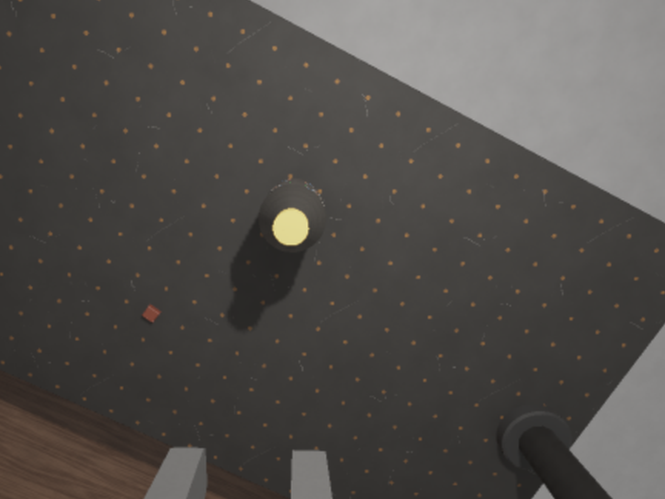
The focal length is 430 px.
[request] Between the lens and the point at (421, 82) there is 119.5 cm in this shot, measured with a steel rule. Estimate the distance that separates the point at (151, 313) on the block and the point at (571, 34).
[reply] 124.9 cm
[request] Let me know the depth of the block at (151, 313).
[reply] 53.5 cm
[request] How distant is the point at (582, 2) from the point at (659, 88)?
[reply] 31.1 cm
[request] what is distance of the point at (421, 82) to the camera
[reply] 119.5 cm
